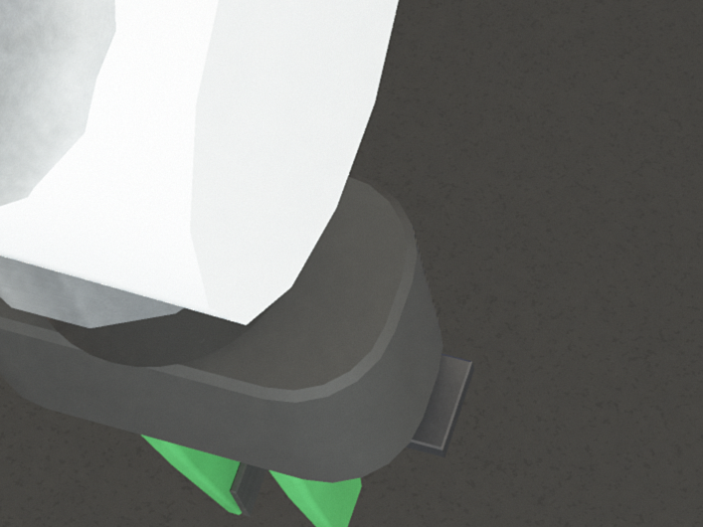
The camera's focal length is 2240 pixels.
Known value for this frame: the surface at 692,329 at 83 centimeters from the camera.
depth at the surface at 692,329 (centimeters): 83
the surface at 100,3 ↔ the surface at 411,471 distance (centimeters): 49.8
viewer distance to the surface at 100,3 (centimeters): 29.6
